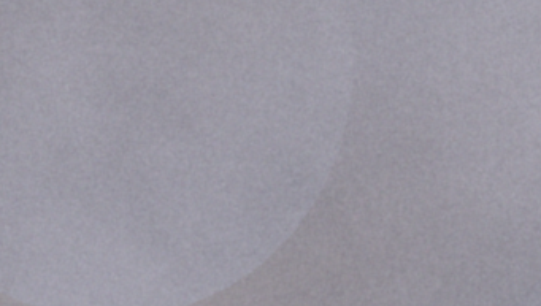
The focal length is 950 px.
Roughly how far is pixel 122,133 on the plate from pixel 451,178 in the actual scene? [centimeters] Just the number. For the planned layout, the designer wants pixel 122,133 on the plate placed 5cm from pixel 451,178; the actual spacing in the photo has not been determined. 6
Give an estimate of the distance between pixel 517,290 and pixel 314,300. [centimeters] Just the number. 3
